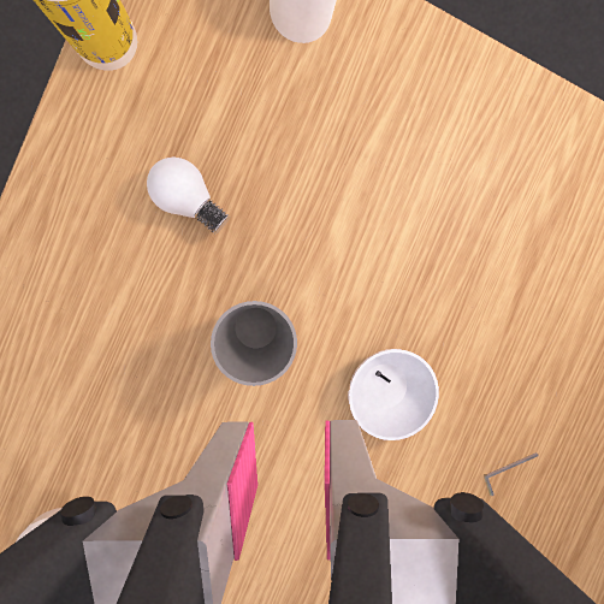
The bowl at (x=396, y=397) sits 0.484 meters from the camera.
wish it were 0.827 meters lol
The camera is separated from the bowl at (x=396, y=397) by 0.484 meters.
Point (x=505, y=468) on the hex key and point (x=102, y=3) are 0.618 meters apart.
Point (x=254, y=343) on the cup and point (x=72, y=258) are 0.205 meters apart.
